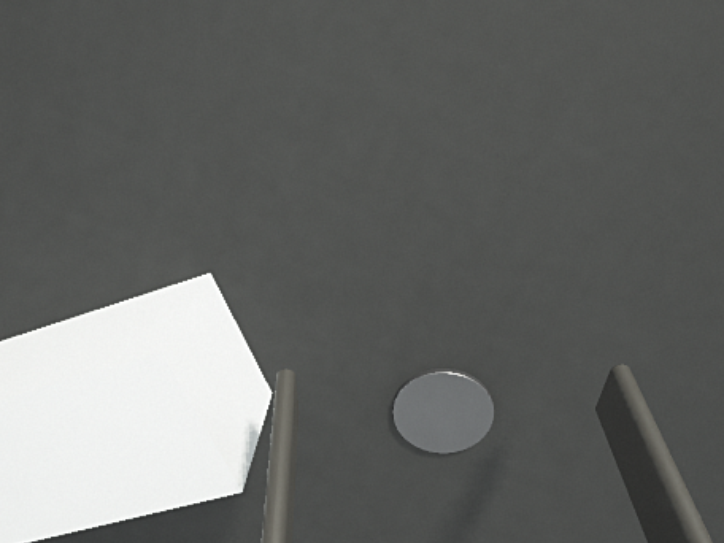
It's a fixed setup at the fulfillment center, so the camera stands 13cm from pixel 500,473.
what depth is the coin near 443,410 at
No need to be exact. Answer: 12cm.
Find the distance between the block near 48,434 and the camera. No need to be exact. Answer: 10cm.
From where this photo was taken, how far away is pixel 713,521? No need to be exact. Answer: 13cm.
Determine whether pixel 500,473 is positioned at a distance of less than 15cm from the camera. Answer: Yep.
